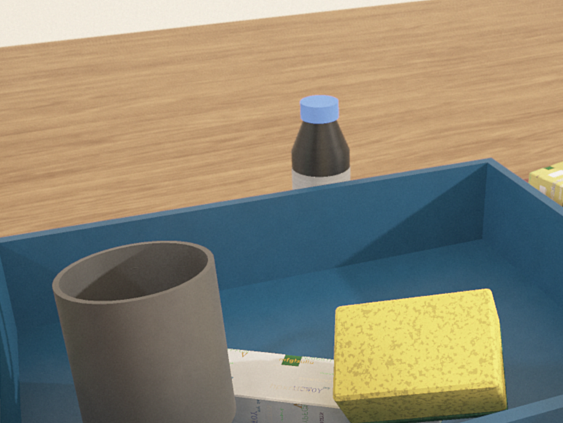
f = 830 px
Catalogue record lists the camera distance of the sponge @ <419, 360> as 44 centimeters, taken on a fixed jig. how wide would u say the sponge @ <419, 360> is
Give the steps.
Distance from the camera = 44.0 cm (given)
Edges: (334, 367), (502, 351)
Size in pixels = √((502 − 334)² + (367 − 351)²) = 169 px
Physical size = distance from the camera × size in pixels / focal length = 44.0 × 169 / 830 = 9.0 cm
